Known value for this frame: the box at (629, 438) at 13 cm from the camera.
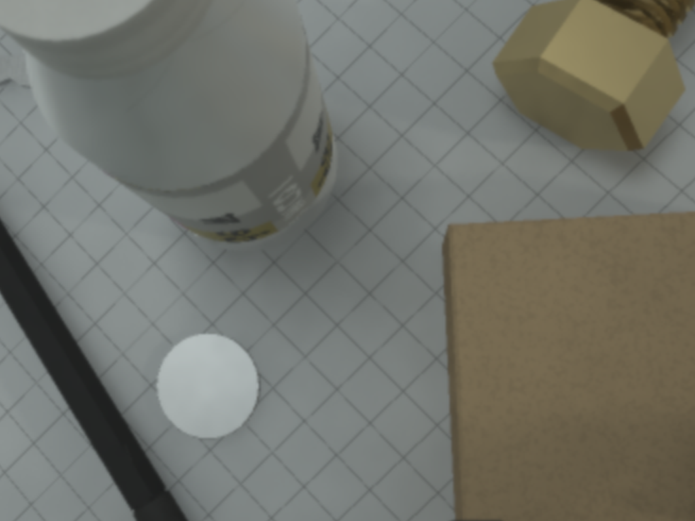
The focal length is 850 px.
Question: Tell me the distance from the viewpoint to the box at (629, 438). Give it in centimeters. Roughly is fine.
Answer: 13 cm

